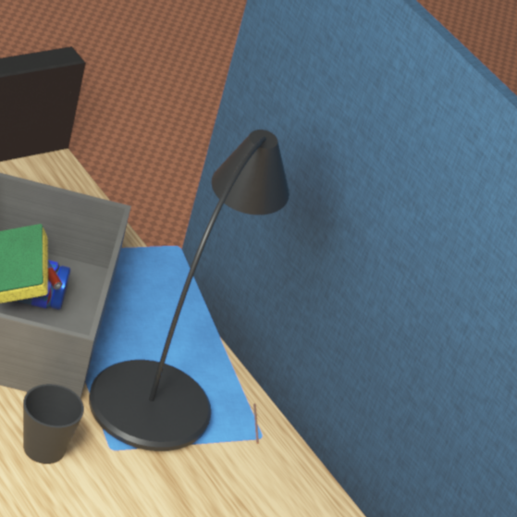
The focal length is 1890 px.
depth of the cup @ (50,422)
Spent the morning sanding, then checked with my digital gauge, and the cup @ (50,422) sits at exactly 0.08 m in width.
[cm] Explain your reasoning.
True size ≈ 8.0 cm (from the question)
Edges: (23, 424), (78, 424)
Size in the image = 78 - 23 = 55 px
Depth = focal length · true size / size in the image = 1890 · 8.0 / 55 = 274.9 cm
